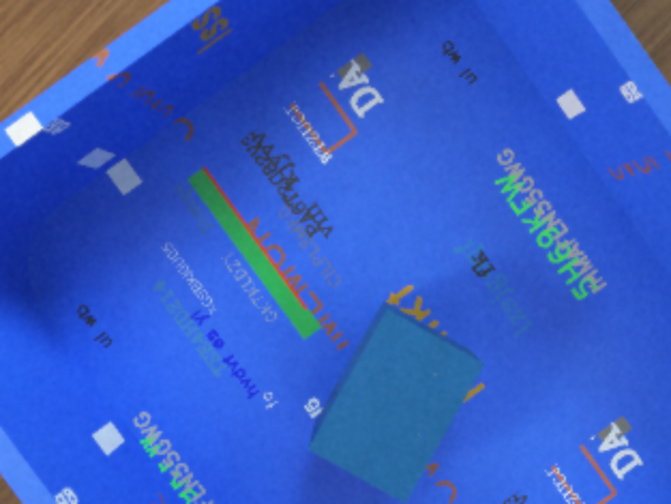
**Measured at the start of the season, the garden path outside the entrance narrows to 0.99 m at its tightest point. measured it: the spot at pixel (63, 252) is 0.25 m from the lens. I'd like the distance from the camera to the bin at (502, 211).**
0.24 m

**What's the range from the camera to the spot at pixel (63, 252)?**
0.25 m

